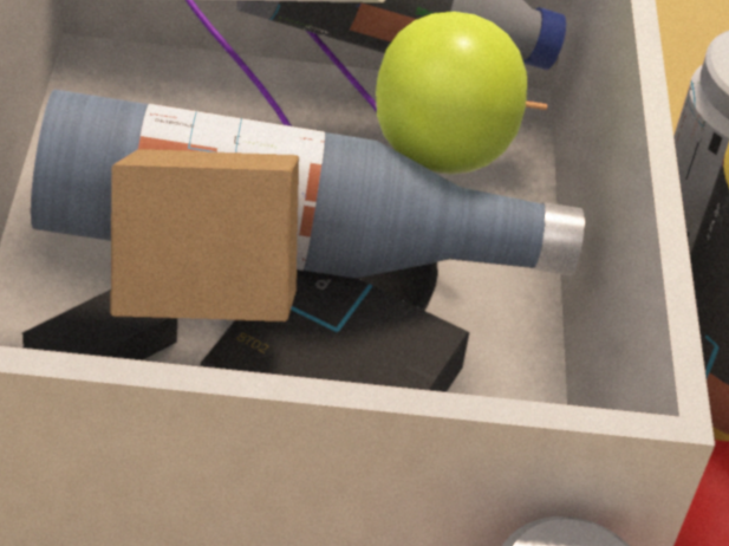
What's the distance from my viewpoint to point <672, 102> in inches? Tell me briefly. Point <672, 102> has a depth from the camera of 36.7 in.
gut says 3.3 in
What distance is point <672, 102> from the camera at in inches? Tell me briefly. The distance between the lens and point <672, 102> is 36.7 in.
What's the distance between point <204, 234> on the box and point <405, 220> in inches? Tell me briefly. Between point <204, 234> on the box and point <405, 220>, the distance is 4.1 in.
